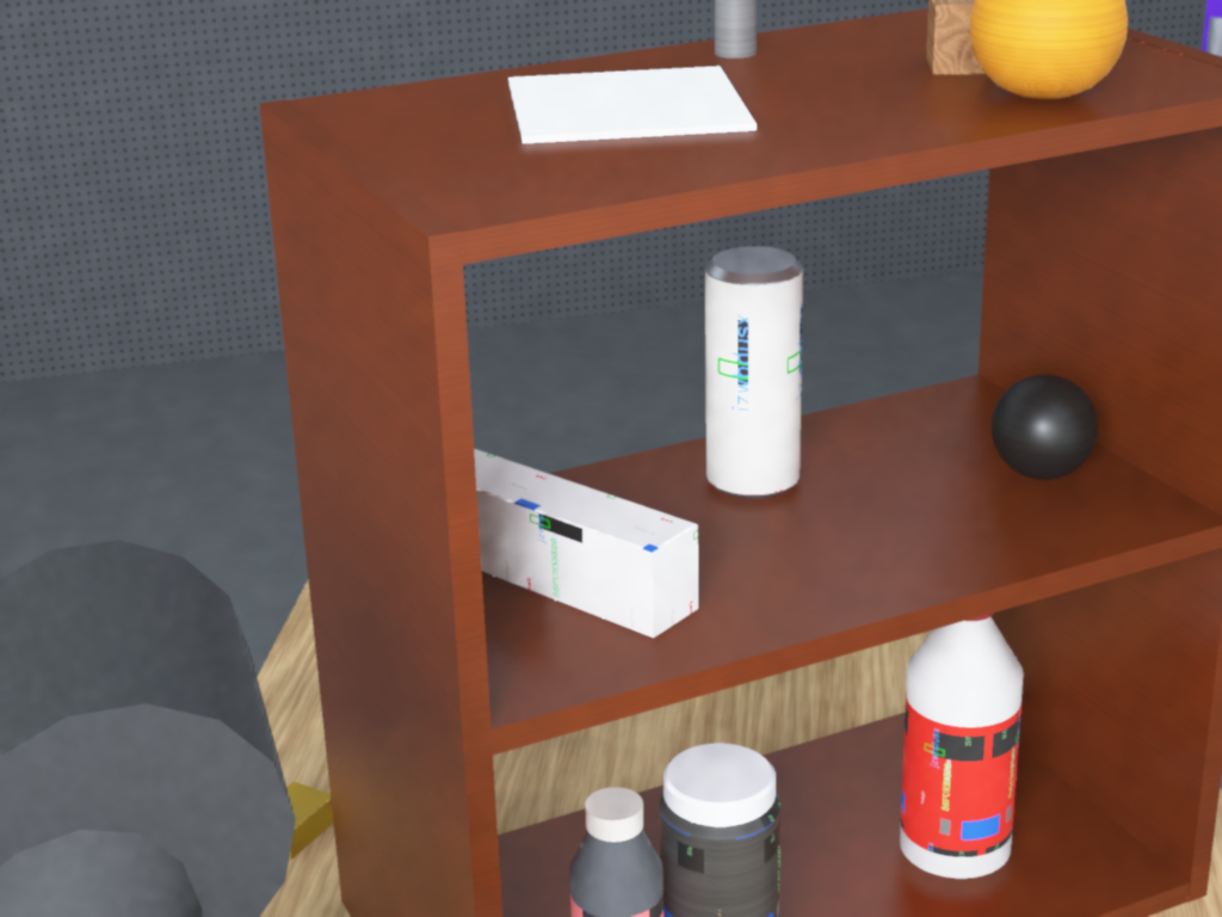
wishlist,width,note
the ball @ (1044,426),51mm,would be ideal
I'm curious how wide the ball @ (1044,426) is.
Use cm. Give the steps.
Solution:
Distance from the camera ≈ 111.9 cm
Endpoints: (991, 427), (1098, 427)
Size in pixels = 1098 - 991 = 107 px
Focal length ≈ 2010 px
Real size = distance from the camera * size in pixels / focal length = 111.9 * 107 / 2010 = 6.0 cm
